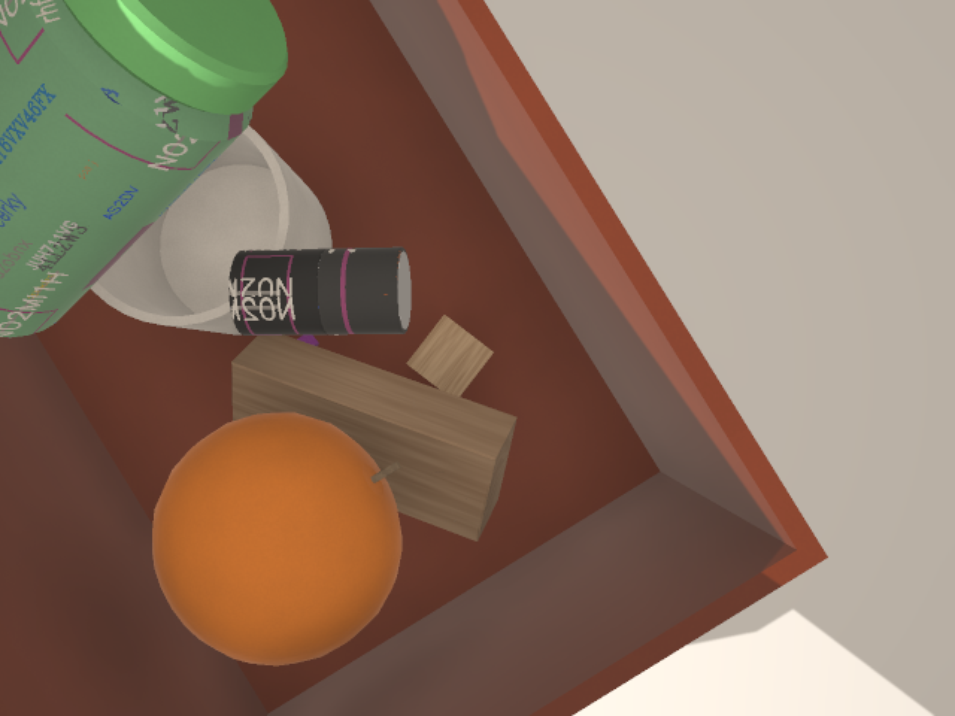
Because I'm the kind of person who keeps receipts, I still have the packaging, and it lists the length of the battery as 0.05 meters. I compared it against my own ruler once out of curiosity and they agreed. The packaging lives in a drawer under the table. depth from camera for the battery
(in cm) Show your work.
Actual span = 5.0 cm, as given
Opposite edges: (228, 293), (411, 290)
Span in the image = √((411 - 228)² + (293 - 290)²) = 183 px
Focal length ≈ 950 px
Distance = focal length × actual span / span in the image = 950 × 5.0 / 183 = 26.0 cm
